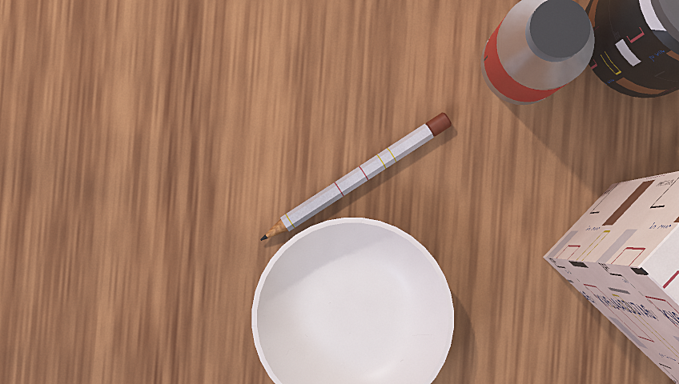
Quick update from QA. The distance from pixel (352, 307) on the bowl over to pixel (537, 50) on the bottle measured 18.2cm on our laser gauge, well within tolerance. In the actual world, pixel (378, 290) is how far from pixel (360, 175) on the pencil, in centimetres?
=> 6.4cm
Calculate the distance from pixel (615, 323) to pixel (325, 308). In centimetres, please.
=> 16cm
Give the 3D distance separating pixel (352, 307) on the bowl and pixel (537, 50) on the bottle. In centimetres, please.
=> 18.2cm
